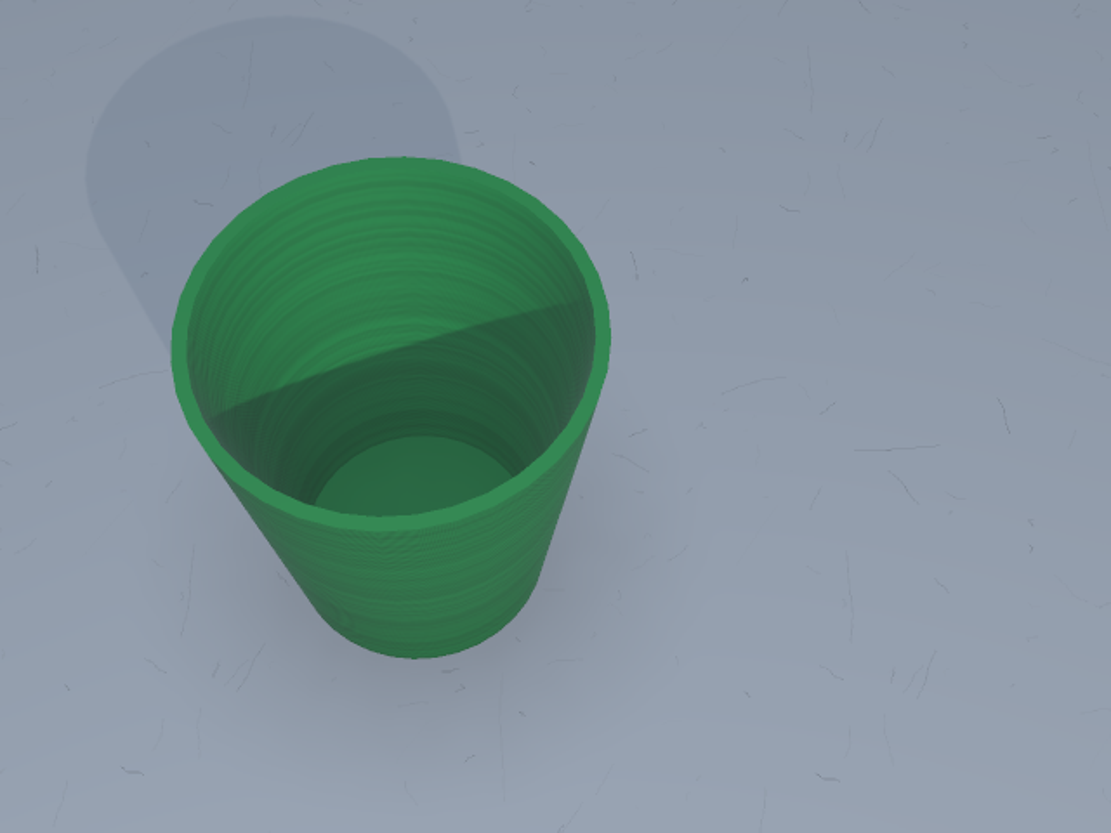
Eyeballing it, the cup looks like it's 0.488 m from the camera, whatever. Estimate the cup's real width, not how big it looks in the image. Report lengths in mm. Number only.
82

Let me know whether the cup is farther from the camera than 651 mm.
No.

